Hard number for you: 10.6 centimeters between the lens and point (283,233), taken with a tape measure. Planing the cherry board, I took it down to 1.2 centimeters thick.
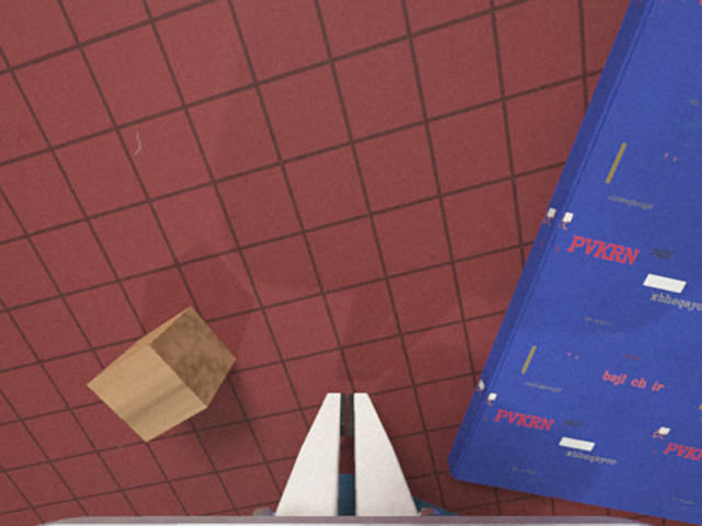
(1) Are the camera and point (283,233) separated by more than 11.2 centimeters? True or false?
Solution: false
